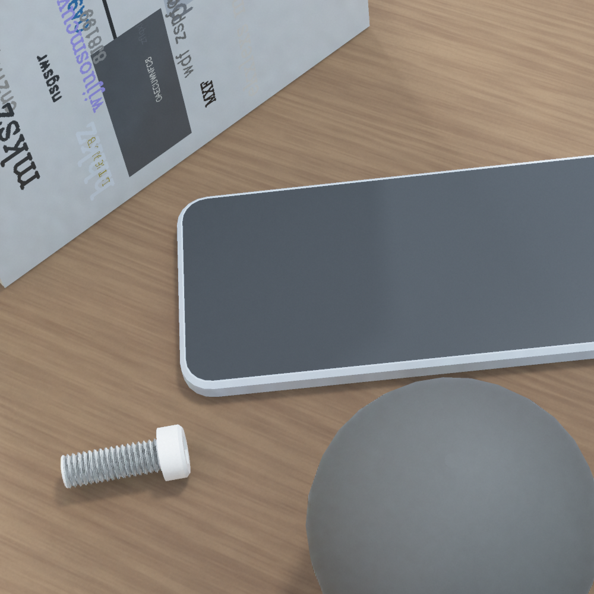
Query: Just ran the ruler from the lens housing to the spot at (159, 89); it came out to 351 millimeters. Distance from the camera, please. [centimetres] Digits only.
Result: 35.1
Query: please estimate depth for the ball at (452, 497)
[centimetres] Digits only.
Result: 25.4
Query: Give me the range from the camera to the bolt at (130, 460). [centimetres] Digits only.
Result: 32.1
